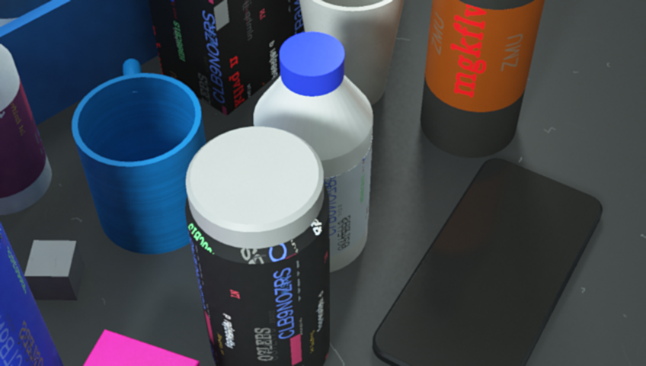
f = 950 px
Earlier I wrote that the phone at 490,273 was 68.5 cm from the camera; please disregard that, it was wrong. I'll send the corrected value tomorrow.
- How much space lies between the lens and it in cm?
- 51.1 cm
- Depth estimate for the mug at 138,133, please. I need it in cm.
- 54.6 cm
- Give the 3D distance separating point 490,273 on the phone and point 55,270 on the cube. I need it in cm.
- 23.1 cm
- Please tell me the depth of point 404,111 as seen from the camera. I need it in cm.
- 60 cm
